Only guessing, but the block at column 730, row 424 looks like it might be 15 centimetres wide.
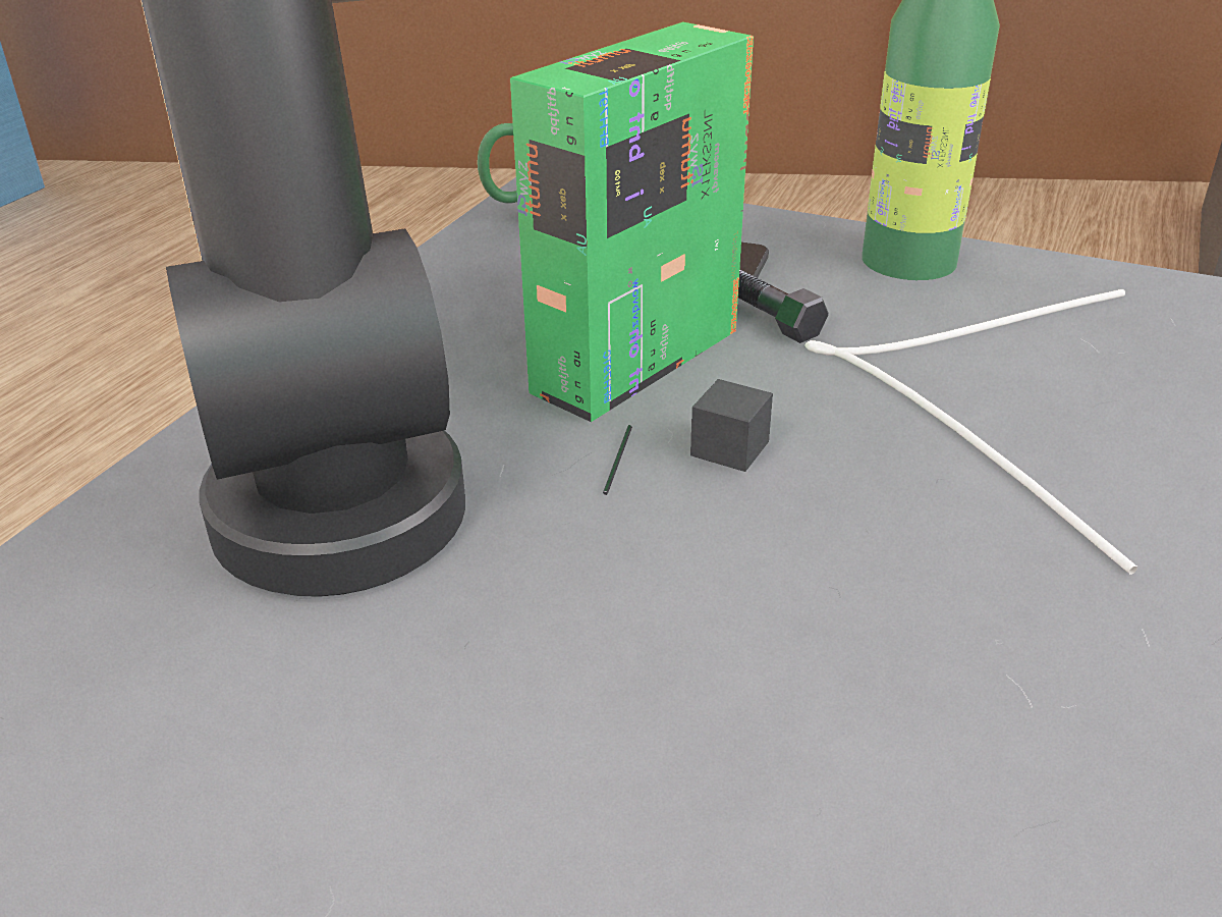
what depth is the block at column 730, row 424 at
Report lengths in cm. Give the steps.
Real size: about 5.1 cm
Edges: (691, 414), (769, 435)
Size in the image = sqrt((769 - 691)^2 + (435 - 414)^2) = 81 px
Focal length: about 1140 px
Distance = focal length * real size / size in the image = 1140 * 5.1 / 81 = 71.8 cm
